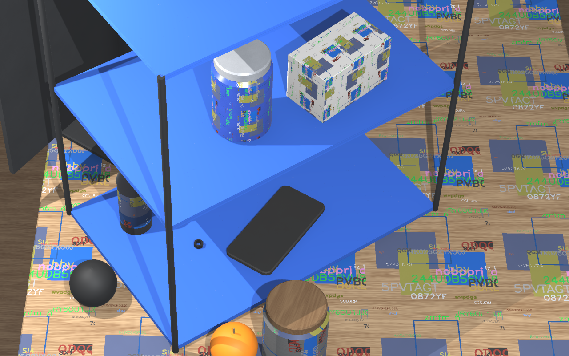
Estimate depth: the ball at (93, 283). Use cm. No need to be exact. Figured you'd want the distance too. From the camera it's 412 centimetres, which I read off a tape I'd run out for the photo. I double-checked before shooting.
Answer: 412 centimetres
